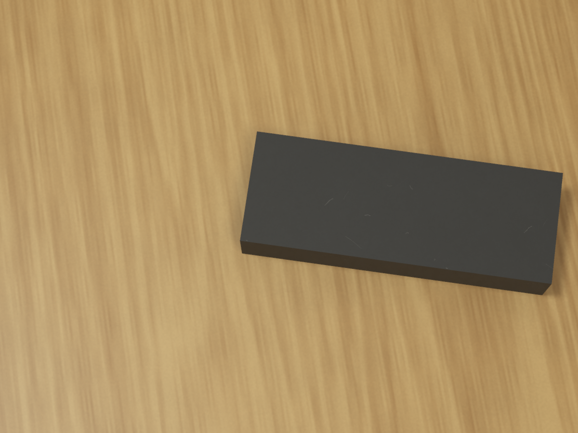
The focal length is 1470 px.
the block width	4 cm.
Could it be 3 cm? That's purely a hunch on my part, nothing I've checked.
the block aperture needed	4 cm.
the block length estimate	9 cm.
